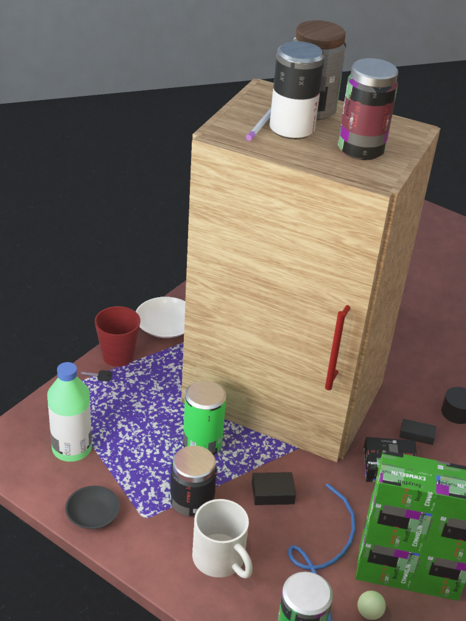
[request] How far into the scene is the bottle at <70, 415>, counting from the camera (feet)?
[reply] 4.8 feet.
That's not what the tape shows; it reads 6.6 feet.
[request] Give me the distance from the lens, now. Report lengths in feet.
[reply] 6.6 feet.
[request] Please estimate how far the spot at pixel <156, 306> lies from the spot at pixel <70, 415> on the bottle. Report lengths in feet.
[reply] I get 1.9 feet.
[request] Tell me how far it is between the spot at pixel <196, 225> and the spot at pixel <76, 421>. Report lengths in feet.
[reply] Straight line: 1.6 feet.
